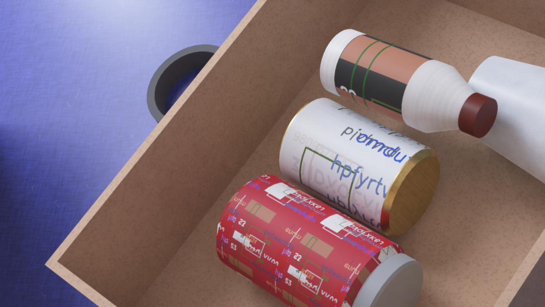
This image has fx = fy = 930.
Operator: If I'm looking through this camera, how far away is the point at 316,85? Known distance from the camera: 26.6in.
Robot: The camera is 26.6in from the point at 316,85.
